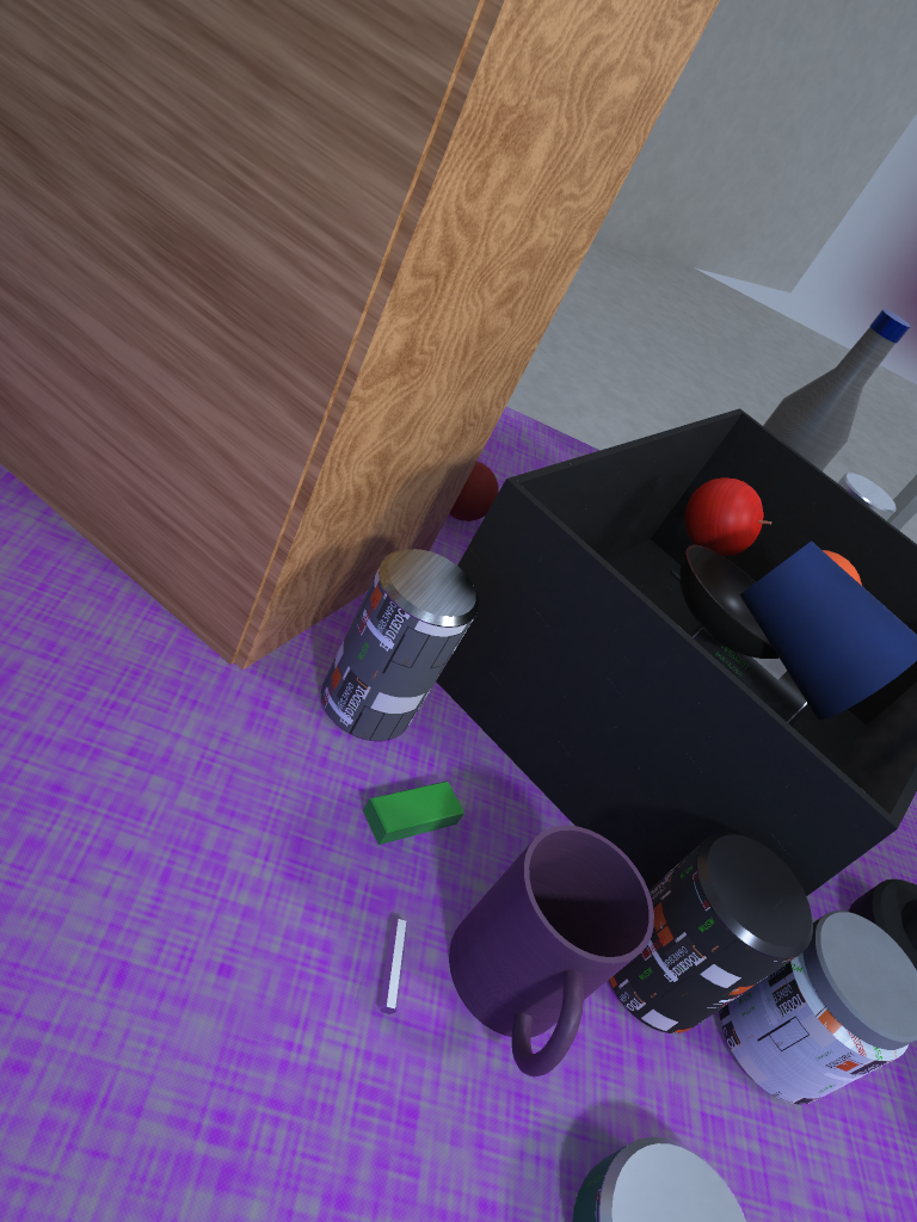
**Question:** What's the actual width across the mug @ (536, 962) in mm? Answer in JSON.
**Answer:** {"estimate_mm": 73}

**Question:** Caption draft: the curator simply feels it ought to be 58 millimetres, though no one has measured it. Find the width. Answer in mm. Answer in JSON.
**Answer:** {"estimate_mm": 73}

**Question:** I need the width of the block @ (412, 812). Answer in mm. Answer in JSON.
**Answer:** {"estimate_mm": 27}

